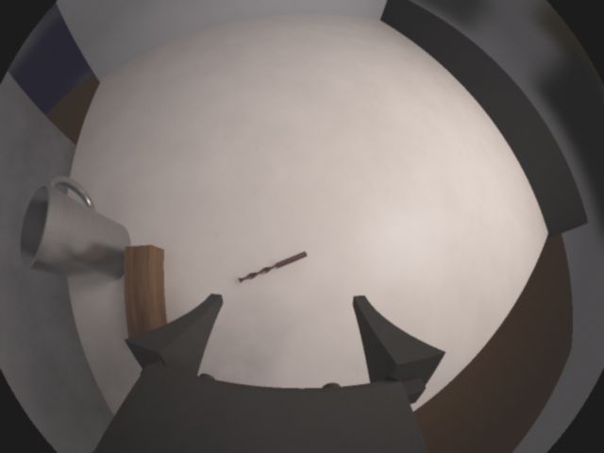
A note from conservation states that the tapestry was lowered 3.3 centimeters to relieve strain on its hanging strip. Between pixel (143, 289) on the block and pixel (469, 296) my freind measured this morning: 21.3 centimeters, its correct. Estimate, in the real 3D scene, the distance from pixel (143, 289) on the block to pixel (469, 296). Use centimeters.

21.3 centimeters

